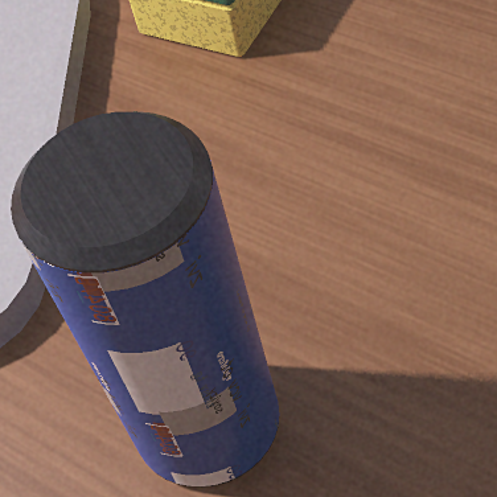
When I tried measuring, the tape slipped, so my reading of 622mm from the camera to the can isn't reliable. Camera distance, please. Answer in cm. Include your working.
True span ~ 5.0 cm
Edge pixels: (79, 343), (237, 255)
Span in the image = sqrt((237 - 79)**2 + (343 - 255)**2) = 181 px
Focal length ~ 1030 px
Depth = focal length * true span / span in the image = 1030 * 5.0 / 181 = 28.5 cm
